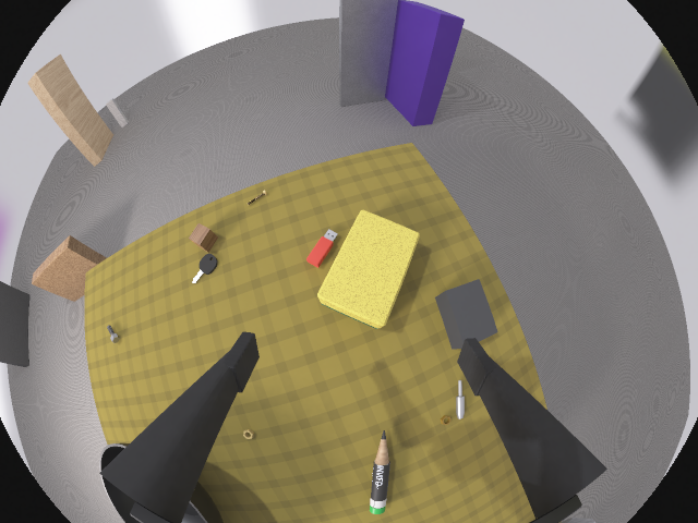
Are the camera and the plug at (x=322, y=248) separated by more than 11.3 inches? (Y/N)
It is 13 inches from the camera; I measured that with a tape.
Y
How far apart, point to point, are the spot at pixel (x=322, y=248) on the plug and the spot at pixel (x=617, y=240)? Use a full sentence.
Between the spot at pixel (x=322, y=248) on the plug and the spot at pixel (x=617, y=240), the distance is 123.4 inches.
